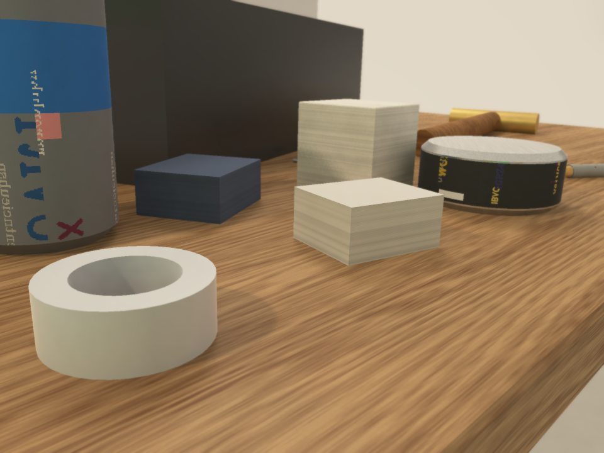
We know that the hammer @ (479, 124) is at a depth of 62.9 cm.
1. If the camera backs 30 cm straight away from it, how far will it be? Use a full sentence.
It works out to 92.9 cm.
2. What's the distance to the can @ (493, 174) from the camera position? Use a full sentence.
The can @ (493, 174) is at a depth of 30.4 cm.
